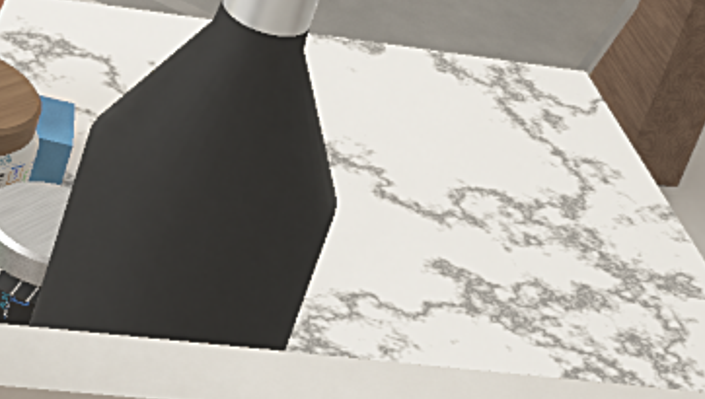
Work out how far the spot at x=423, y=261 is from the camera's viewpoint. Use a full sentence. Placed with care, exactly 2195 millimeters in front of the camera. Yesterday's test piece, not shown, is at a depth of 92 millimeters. Seen from the camera, the spot at x=423, y=261 lies at a depth of 2195 millimeters.
